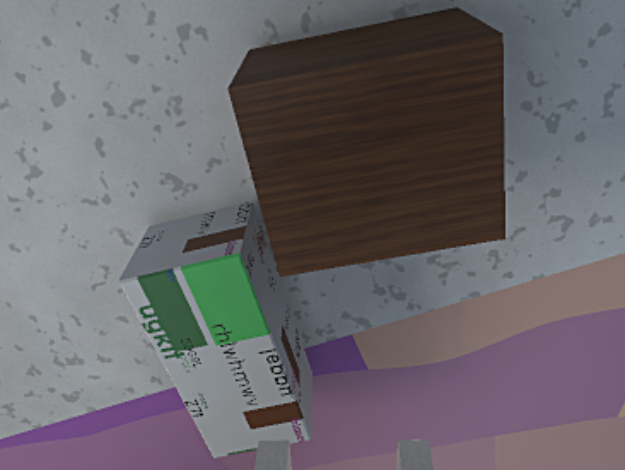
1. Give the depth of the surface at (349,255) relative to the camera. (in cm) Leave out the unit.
16.8
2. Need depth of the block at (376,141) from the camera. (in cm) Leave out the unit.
15.3
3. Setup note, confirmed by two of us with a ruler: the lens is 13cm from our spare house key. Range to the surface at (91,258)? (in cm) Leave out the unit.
23.1
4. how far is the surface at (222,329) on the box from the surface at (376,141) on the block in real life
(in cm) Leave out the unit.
8.6
